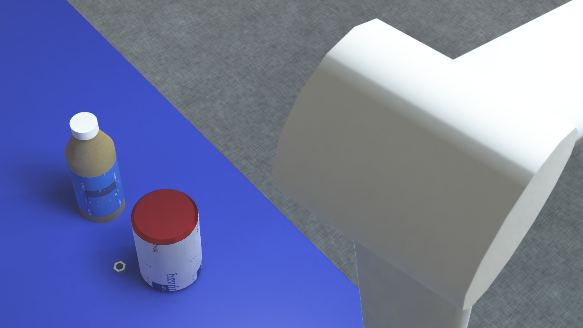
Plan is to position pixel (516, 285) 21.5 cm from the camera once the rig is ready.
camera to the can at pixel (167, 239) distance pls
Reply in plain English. Around 97.9 cm.
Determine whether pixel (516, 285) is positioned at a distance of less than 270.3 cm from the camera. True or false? true
